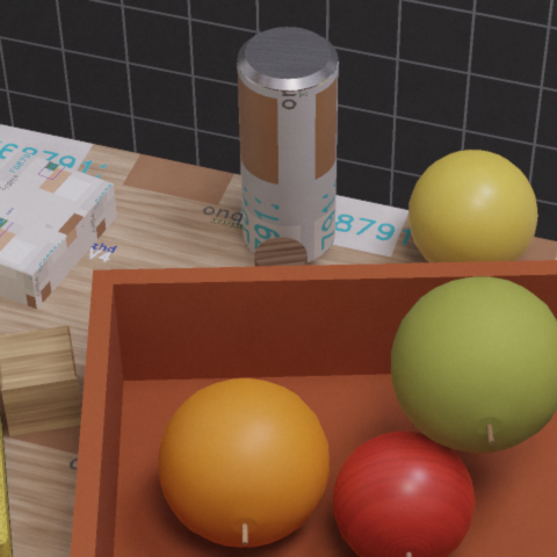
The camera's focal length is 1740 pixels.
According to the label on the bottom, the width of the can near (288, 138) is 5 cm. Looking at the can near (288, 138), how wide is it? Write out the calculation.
True size = 5.0 cm (given)
So the width is 5.0 cm.
